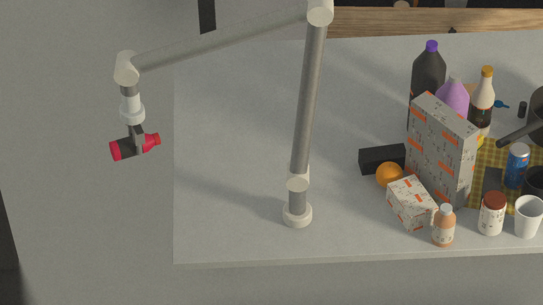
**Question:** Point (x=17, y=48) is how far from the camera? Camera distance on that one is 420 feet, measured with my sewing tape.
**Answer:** That 420 feet doesn't fit this picture. I'd estimate 15.2 feet.

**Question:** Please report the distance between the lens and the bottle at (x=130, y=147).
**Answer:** 9.7 feet

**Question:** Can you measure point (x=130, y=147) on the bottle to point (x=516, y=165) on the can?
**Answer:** 3.2 feet

